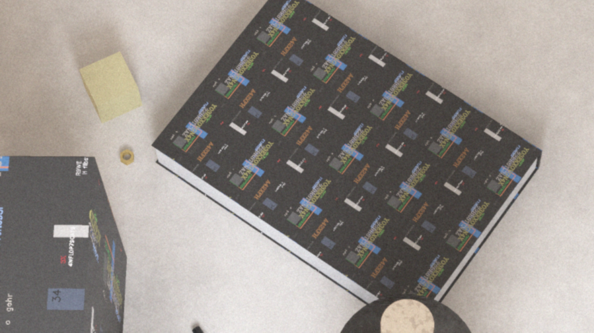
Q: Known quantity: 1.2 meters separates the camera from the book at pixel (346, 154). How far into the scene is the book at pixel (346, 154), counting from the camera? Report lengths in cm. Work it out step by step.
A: Distance = 120.0 cm (your figure)
Answer: 120.0 cm
